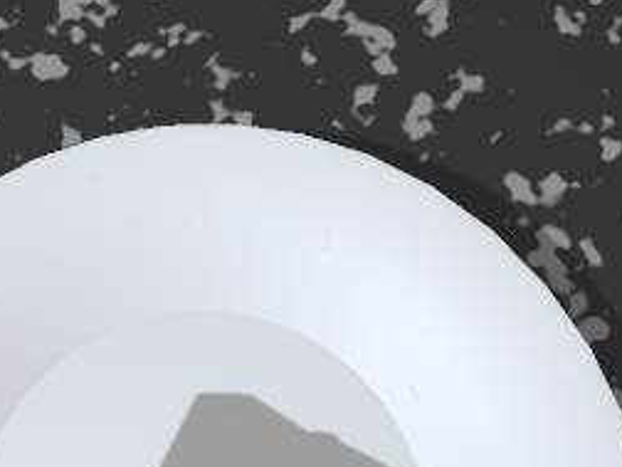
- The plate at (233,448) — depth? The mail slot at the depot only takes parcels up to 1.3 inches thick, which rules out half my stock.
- around 6.3 inches
